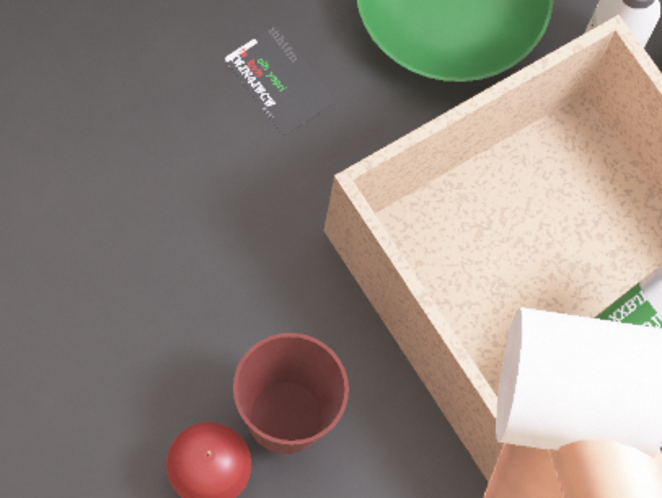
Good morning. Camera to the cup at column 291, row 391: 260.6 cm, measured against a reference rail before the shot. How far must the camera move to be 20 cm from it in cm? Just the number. 240.6
